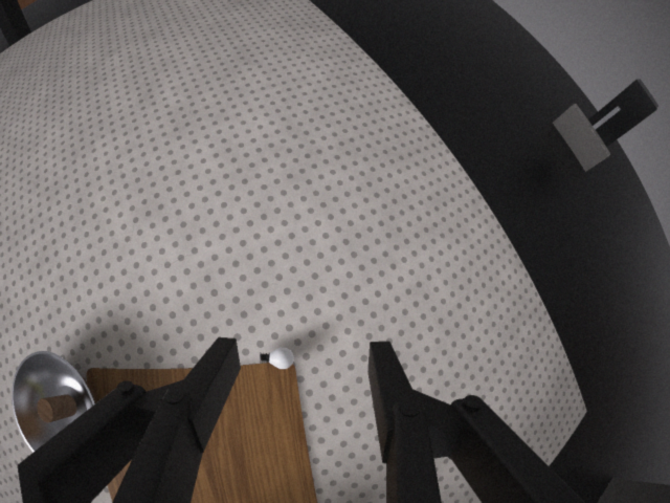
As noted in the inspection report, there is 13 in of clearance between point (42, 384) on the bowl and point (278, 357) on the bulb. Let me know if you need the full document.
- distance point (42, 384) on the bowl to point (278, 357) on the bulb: 13 in
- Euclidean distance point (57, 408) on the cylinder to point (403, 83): 75 in
